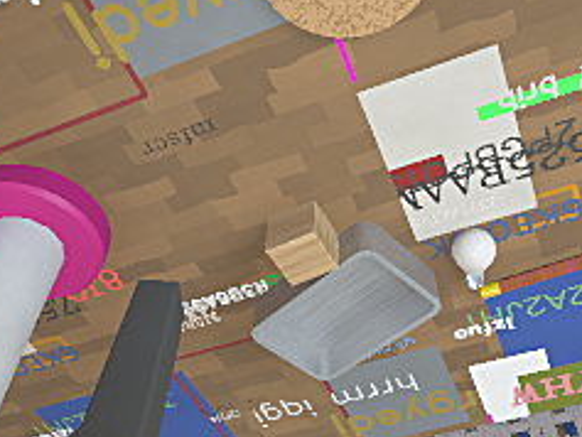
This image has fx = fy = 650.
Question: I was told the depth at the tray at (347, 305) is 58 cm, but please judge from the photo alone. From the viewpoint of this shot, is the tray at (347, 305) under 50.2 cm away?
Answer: yes

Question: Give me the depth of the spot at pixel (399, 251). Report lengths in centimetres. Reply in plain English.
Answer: Maybe 39 cm.

